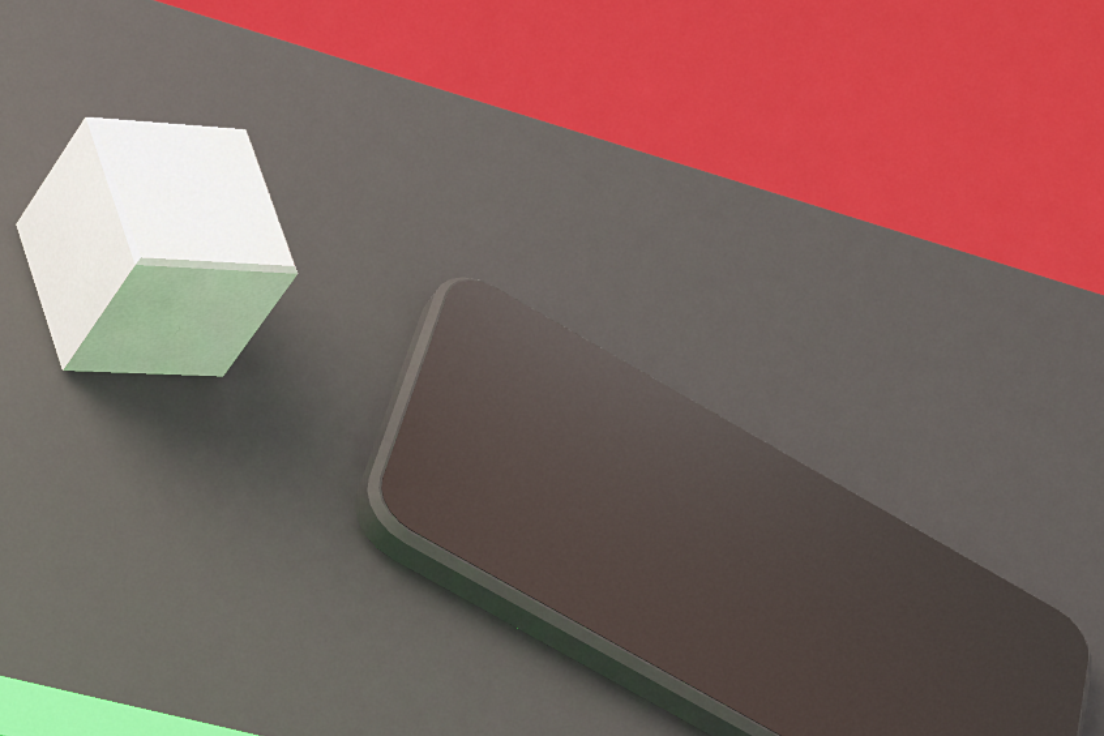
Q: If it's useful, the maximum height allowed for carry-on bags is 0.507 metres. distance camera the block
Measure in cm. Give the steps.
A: True size: about 5.0 cm
Endpoints: (23, 242), (289, 252)
Apparent size = sqrt((289 - 23)^2 + (252 - 242)^2) = 266 px
Focal length: about 4050 px
Distance from the camera = focal length * true size / apparent size = 4050 * 5.0 / 266 = 76.1 cm
